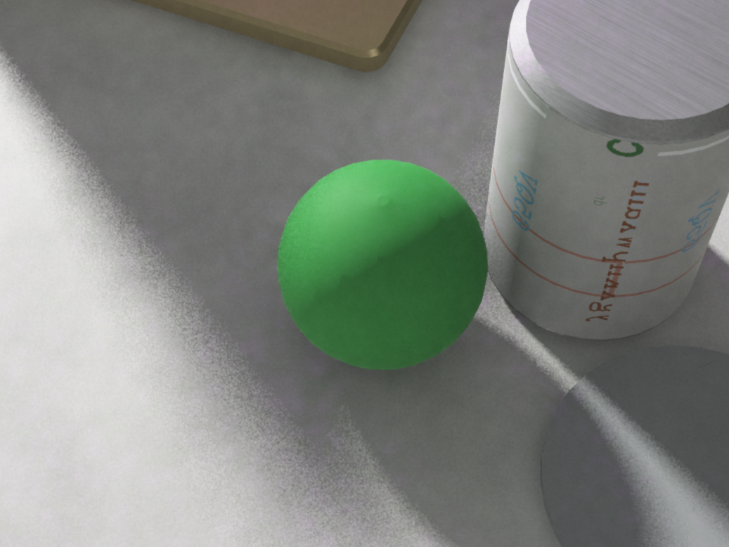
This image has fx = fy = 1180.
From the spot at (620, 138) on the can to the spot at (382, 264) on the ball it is 77 mm.
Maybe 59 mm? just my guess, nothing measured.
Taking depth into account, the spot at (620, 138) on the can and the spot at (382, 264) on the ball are 77 mm apart.
